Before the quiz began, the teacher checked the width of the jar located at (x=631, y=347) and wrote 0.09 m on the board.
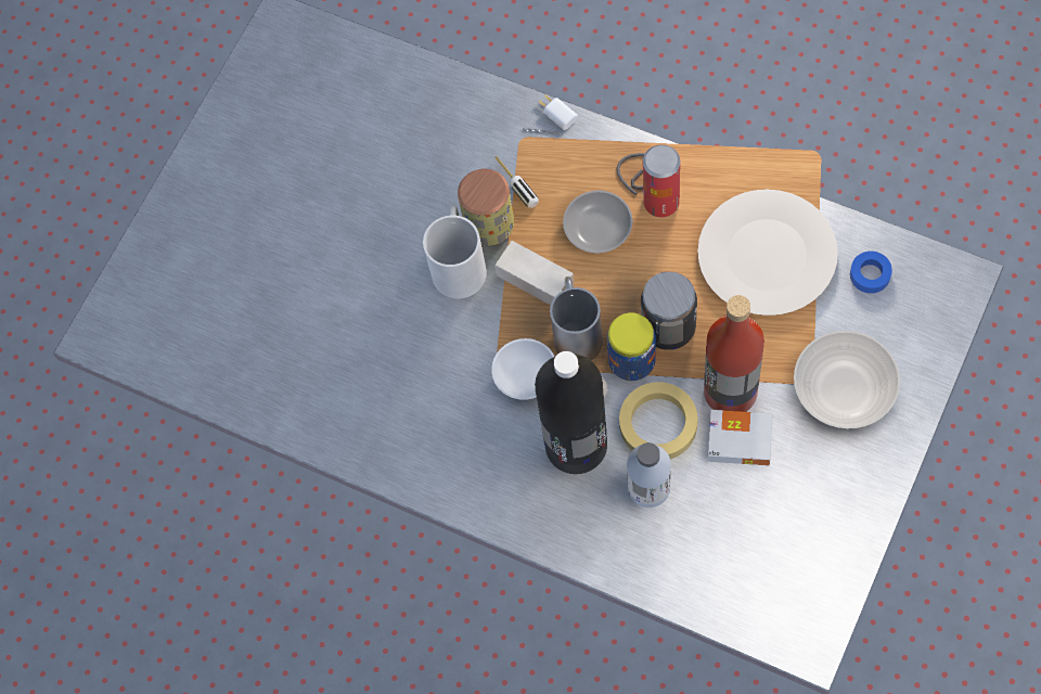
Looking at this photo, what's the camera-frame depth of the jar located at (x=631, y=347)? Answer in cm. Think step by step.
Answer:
Real size = 9.0 cm (your figure)
Opposite edges: (607, 347), (655, 347)
Size in pixels = 655 - 607 = 48 px
Focal length ≈ 1890 px
Depth = focal length * real size / size in pixels = 1890 * 9.0 / 48 = 354.4 cm
